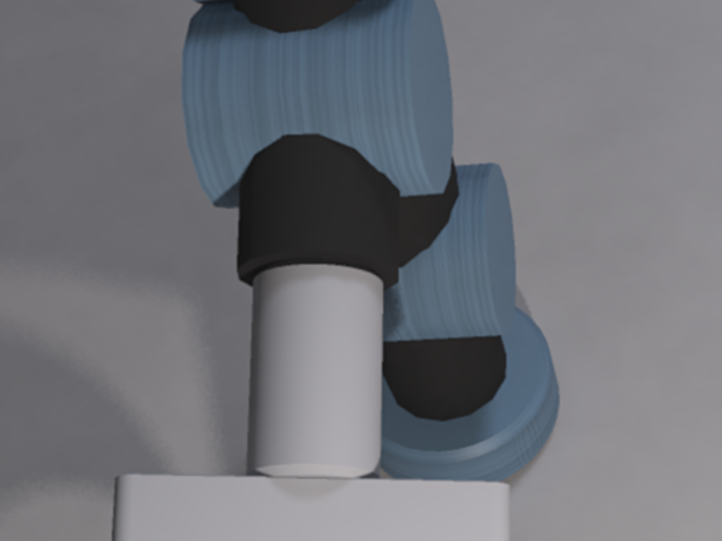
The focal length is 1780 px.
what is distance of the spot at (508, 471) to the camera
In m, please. 0.865 metres
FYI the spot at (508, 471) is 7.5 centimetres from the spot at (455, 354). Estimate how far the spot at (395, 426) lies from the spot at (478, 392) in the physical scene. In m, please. 0.043 metres
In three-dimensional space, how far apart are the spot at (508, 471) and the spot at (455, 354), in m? 0.075 metres
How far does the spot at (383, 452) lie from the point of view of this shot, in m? 0.833 metres
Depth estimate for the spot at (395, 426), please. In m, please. 0.832 metres
